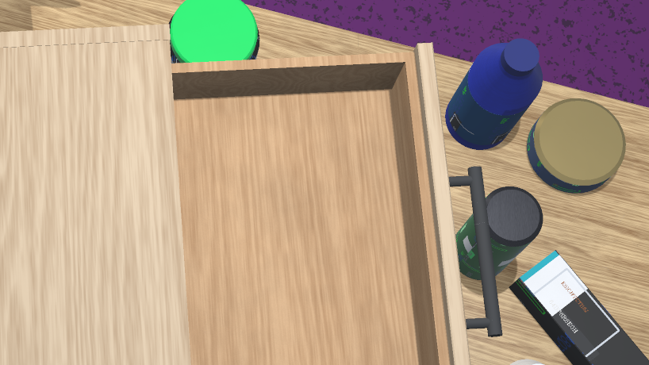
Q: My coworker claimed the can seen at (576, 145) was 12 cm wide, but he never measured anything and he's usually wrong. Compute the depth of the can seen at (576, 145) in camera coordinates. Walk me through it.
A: Real span ≈ 9.0 cm
Opposite edges: (541, 180), (609, 112)
Span in pixels = sqrt((609 - 541)^2 + (180 - 112)^2) = 96 px
Focal length ≈ 1580 px
Distance = focal length * real span / span in pixels = 1580 * 9.0 / 96 = 148.1 cm
